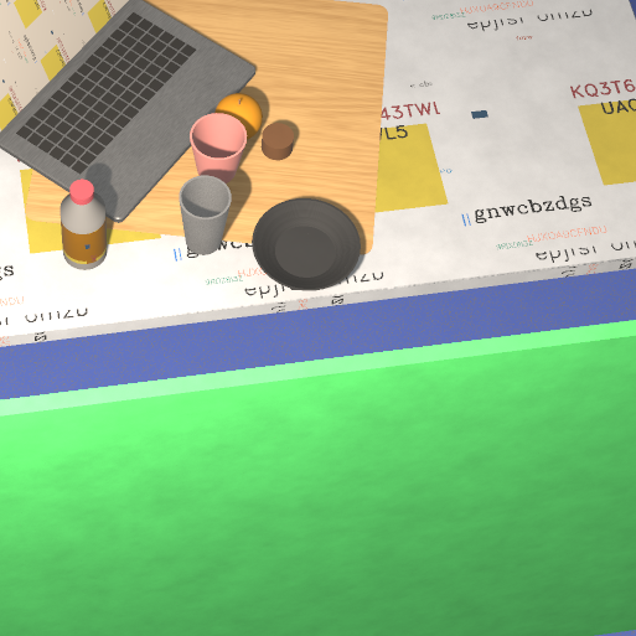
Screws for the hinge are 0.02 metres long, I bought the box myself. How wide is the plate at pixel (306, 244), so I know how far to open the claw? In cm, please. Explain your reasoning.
Distance from the camera ≈ 249.1 cm
Endpoints: (252, 244), (360, 244)
Size in the image = 360 − 252 = 108 px
Focal length ≈ 1910 px
Real size = distance from the camera × size in the image / focal length = 249.1 × 108 / 1910 = 14.1 cm
